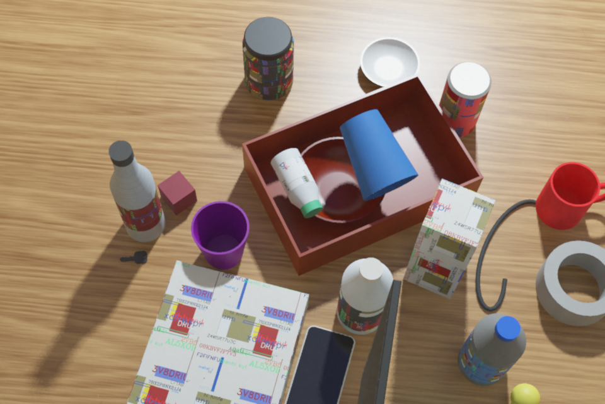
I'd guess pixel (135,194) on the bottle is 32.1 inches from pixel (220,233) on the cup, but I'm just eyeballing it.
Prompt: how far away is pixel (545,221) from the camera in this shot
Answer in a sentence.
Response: The camera is separated from pixel (545,221) by 53 inches.

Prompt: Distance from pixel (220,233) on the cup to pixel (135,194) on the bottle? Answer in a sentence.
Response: As the crow flies, pixel (135,194) on the bottle to pixel (220,233) on the cup is 7 inches.

